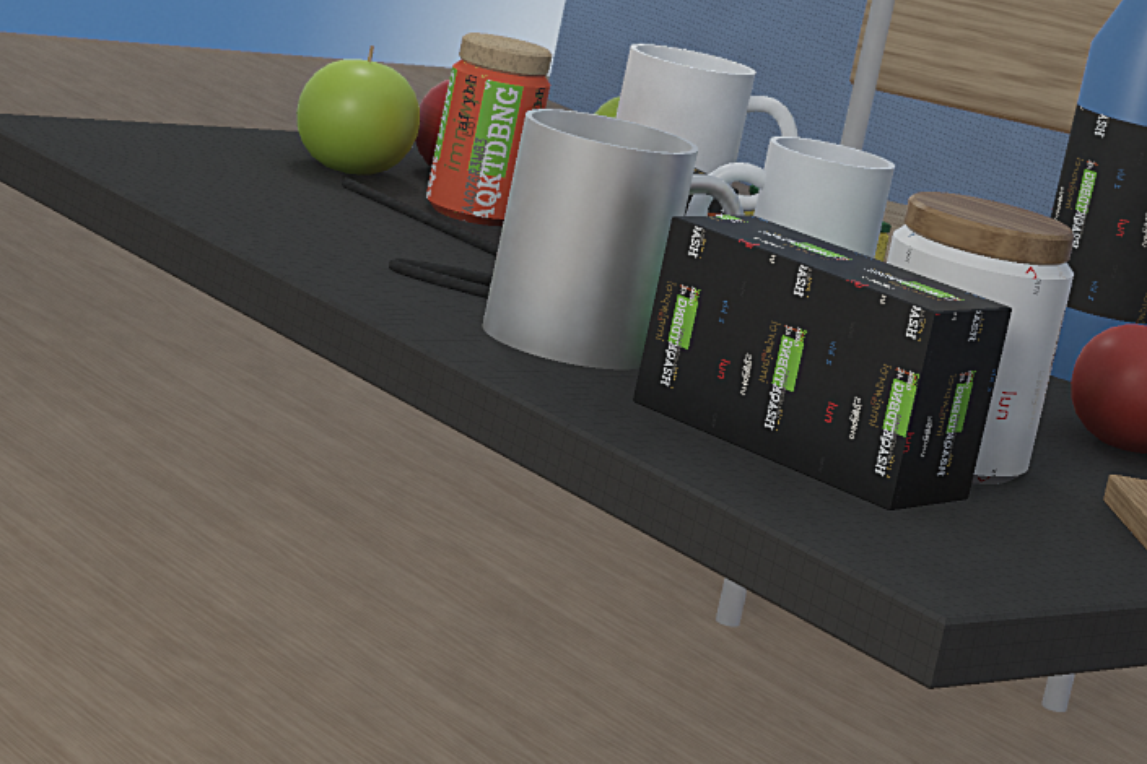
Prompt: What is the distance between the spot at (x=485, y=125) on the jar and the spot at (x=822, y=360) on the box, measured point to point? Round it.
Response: 0.4 meters

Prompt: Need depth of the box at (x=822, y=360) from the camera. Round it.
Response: 1.3 meters

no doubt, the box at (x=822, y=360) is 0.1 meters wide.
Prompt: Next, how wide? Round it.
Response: 0.1 meters

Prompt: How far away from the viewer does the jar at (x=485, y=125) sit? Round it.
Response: 1.7 meters

